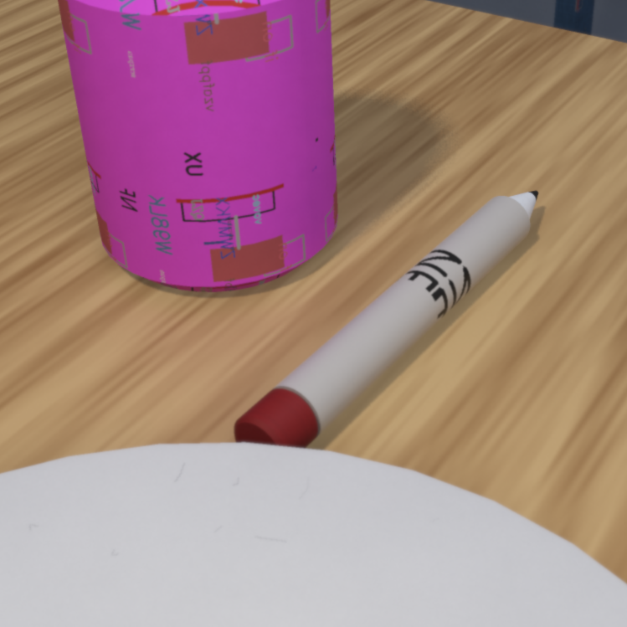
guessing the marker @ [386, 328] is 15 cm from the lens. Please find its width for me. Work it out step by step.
Distance ≈ 28.6 cm
Opposite edges: (373, 301), (411, 345)
Size in the image = √((411 − 373)² + (345 − 301)²) = 58 px
Focal length ≈ 1130 px
Physical size = distance × size in the image ÷ focal length = 28.6 × 58 ÷ 1130 = 1.5 cm
